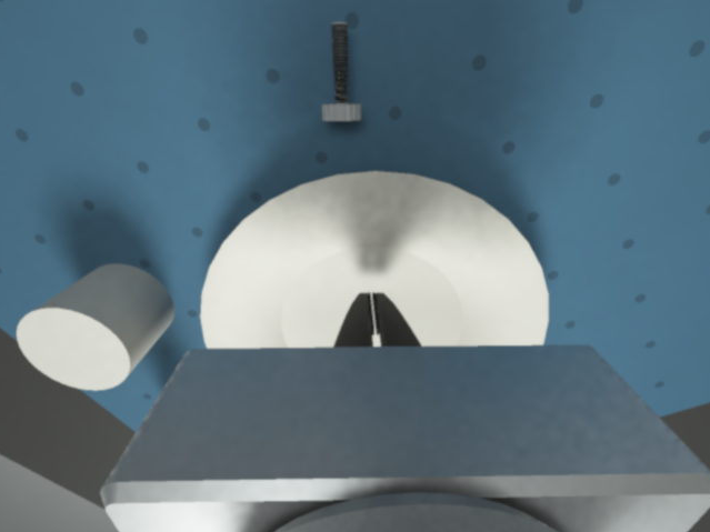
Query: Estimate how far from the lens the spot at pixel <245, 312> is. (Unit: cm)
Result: 15.7cm
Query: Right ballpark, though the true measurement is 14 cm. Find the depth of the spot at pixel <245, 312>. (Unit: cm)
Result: 14cm
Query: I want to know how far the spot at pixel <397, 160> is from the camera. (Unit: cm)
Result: 11.8cm
